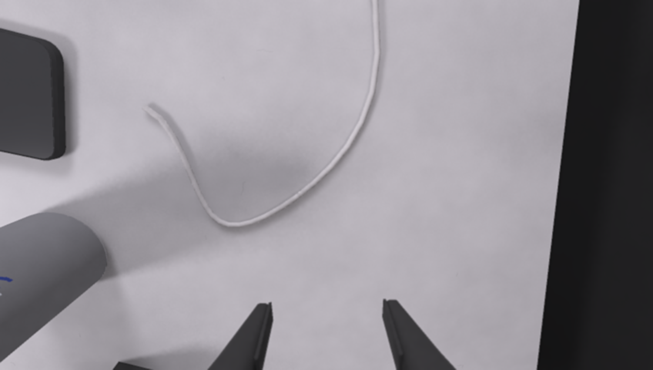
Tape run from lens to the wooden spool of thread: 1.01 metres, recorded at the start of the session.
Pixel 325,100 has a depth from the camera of 0.18 metres.
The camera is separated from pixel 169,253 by 0.21 metres.
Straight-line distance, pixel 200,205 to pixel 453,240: 0.2 metres.
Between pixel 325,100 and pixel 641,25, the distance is 0.31 metres.
